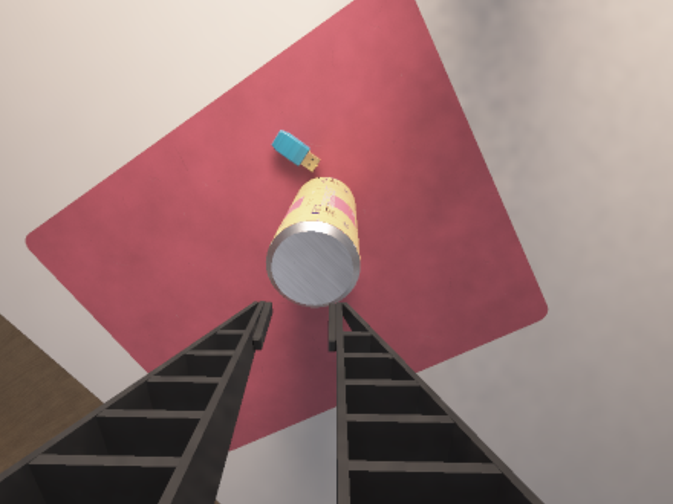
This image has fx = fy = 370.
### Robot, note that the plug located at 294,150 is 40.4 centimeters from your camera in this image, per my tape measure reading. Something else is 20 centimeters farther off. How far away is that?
It works out to 60.4 centimeters.

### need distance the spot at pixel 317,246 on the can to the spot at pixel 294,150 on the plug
Straight line: 17.8 centimeters.

